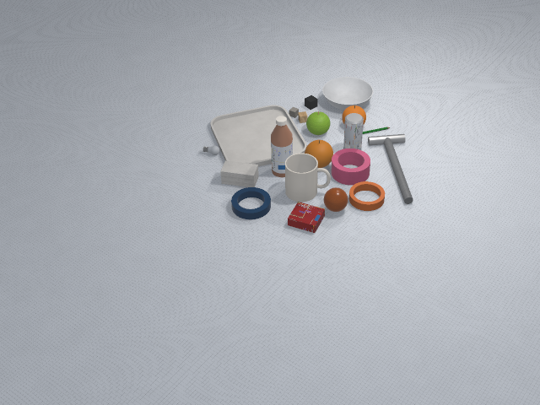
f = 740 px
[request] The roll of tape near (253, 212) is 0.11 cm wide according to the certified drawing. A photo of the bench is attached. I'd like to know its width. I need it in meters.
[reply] Roughly 0.11 m. The 0.11 cm figure must have the wrong number or unit.
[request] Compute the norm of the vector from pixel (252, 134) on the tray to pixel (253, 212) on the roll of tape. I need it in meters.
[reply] roughly 0.39 m
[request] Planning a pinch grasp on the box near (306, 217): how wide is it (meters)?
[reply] 0.08 m or so.
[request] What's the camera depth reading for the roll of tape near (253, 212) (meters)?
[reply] It's roughly 2.01 m from the lens.
